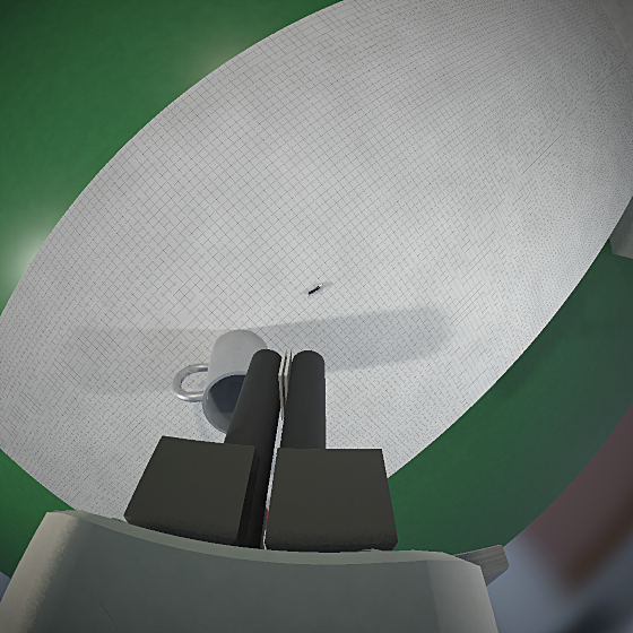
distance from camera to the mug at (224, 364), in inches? About 10.9 inches.
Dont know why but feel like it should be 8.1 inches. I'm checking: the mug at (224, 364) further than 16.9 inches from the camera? No.
